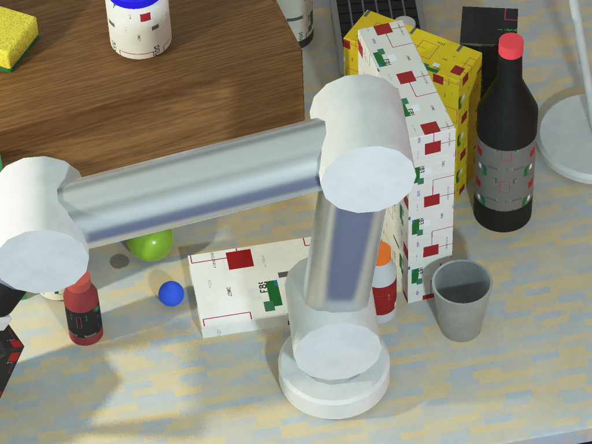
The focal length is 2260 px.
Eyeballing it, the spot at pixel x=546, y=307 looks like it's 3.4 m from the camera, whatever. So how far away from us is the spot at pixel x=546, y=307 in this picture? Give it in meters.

around 2.84 m

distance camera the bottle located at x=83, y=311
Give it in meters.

around 2.78 m

